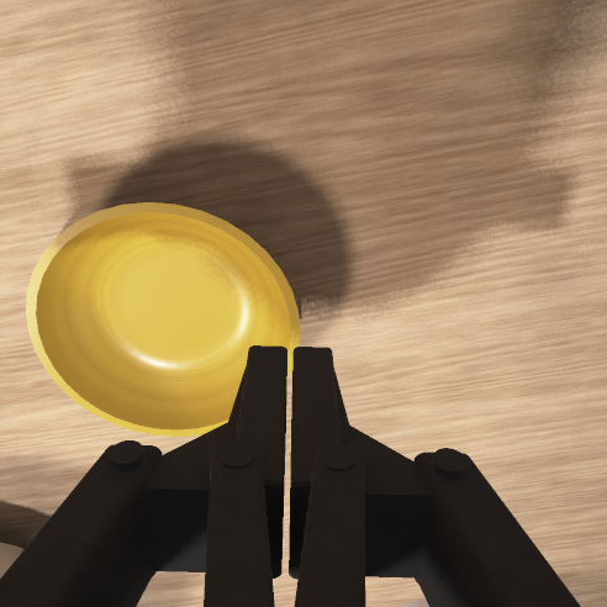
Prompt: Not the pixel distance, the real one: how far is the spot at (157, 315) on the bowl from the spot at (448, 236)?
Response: approximately 0.1 meters

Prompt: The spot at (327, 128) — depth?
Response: approximately 0.17 meters

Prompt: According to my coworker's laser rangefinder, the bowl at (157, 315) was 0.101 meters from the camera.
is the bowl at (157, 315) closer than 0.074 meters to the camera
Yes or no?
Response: no

